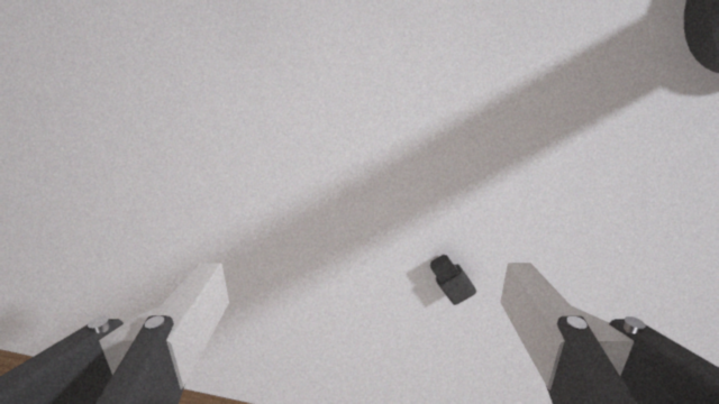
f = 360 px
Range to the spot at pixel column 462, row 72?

20.9 centimetres

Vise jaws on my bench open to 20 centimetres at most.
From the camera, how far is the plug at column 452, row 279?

25 centimetres

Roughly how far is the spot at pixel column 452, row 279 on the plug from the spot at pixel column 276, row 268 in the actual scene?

12.5 centimetres

